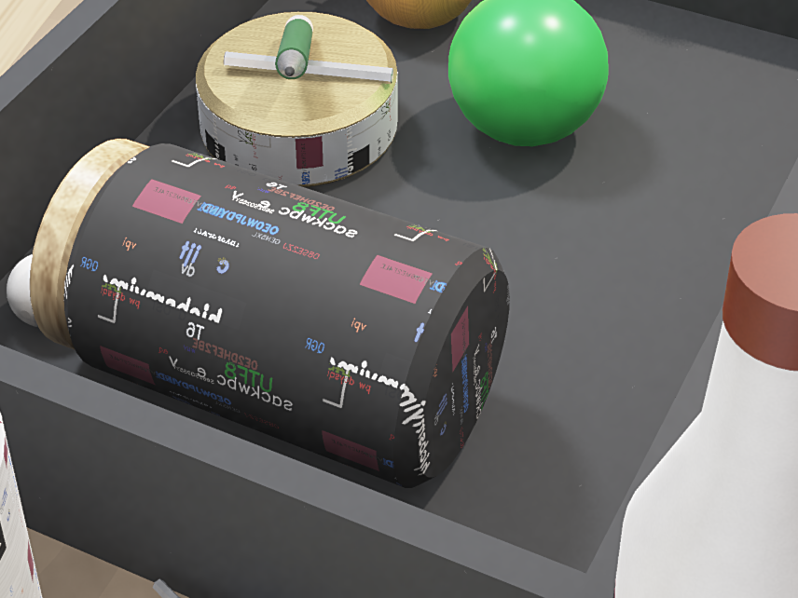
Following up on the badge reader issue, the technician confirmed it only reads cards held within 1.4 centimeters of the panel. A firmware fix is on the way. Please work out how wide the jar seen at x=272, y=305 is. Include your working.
Depth: about 60.1 cm
Endpoints: (228, 418), (304, 188)
Span in the image = sqrt((304 - 228)^2 + (418 - 188)^2) = 242 px
Focal length: about 1760 px
Physical span = depth * span in the image / focal length = 60.1 * 242 / 1760 = 8.3 cm
